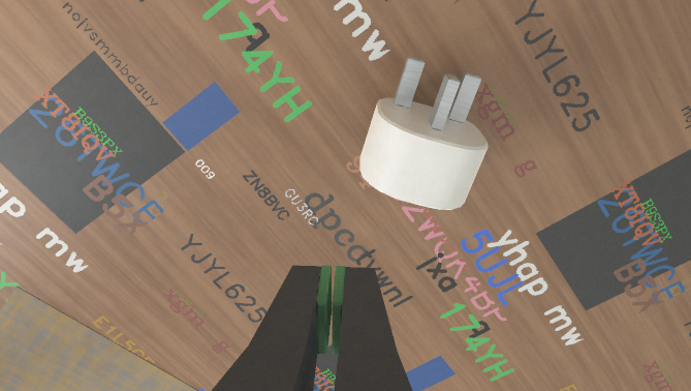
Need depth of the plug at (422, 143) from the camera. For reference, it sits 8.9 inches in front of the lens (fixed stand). 8.9 inches
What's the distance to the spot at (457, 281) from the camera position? 13.1 inches
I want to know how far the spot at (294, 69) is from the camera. 10.7 inches
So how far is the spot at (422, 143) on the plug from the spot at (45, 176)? 9.1 inches
